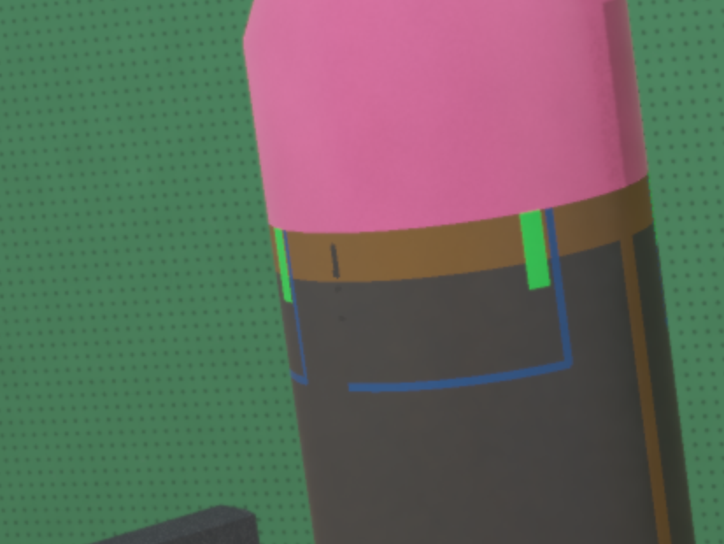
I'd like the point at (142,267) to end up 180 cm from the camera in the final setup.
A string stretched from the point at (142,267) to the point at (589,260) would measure 274.5 cm.
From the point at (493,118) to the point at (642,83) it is 245.9 cm.
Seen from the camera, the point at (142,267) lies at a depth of 334.8 cm.
